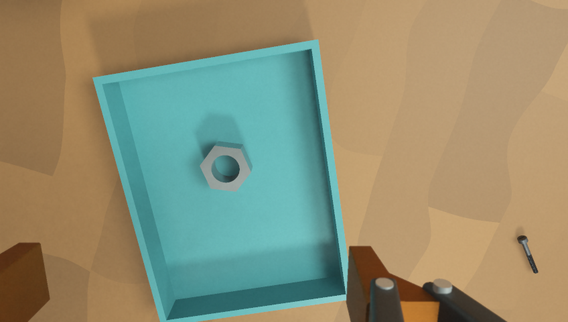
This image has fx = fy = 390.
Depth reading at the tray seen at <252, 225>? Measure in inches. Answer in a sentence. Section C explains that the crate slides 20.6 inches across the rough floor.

The distance from the camera to the tray seen at <252, 225> is 9.8 inches.

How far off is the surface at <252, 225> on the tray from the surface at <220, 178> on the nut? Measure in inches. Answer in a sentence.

From the surface at <220, 178> on the nut to the surface at <252, 225> on the tray it is 1.5 inches.

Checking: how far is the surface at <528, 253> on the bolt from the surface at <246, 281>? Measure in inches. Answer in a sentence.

A string stretched from the surface at <528, 253> on the bolt to the surface at <246, 281> would measure 7.2 inches.

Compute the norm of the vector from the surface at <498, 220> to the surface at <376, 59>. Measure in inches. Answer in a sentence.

The straight-line distance between the surface at <498, 220> and the surface at <376, 59> is 5.1 inches.

